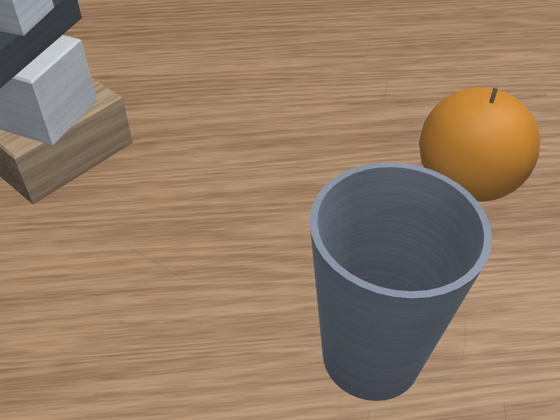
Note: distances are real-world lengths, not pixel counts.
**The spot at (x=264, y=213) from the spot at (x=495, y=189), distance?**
13.7 cm

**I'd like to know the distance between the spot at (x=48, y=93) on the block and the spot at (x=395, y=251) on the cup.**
20.8 cm

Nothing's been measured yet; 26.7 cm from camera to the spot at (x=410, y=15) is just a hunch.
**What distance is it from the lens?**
54.9 cm

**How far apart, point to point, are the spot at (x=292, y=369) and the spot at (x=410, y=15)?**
35.8 cm

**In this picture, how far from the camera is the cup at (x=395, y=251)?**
30.1 cm

